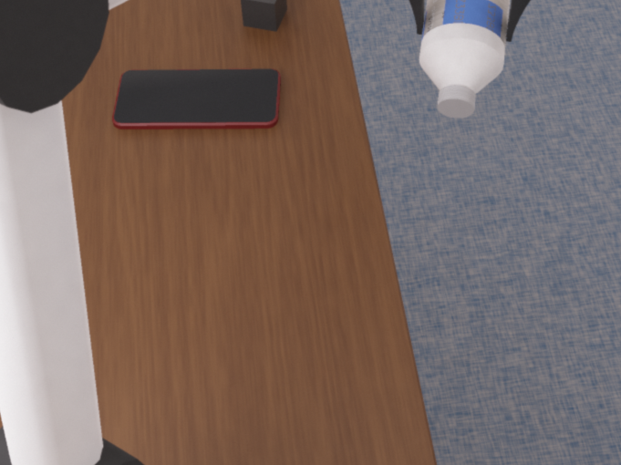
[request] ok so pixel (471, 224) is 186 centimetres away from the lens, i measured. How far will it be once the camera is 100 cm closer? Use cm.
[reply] 86 cm
